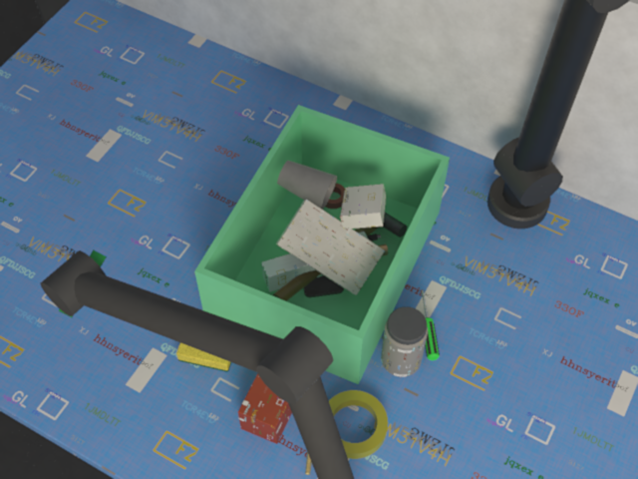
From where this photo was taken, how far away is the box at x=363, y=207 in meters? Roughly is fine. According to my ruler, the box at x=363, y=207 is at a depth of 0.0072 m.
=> It looks closer to 1.6 m, so I'd double-check that 0.0072 m.
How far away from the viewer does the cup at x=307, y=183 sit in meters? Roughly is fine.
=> 1.6 m
